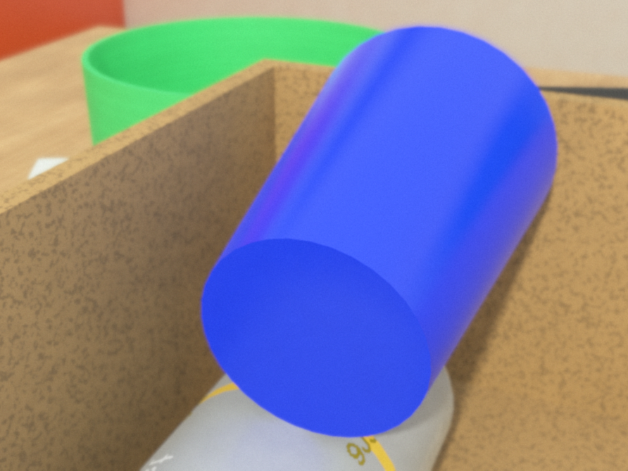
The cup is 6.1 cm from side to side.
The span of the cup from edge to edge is 6.1 cm.
